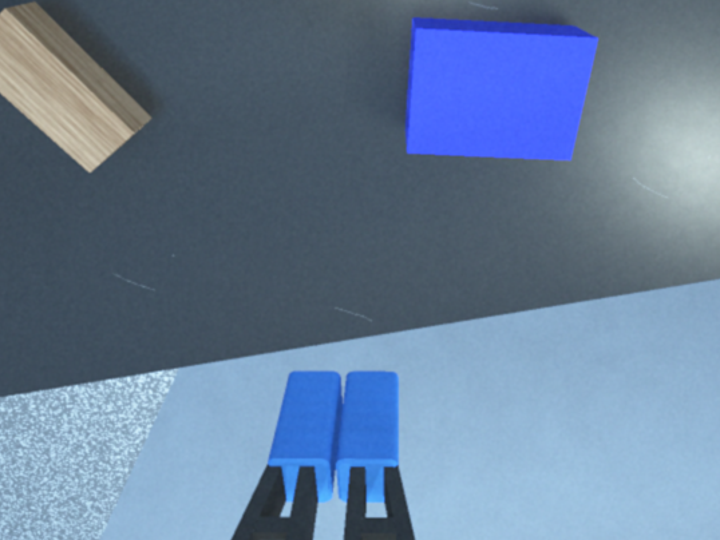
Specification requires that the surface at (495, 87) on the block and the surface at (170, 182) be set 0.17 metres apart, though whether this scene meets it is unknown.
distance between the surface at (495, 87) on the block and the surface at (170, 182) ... 0.179 metres
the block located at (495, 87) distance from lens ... 0.241 metres
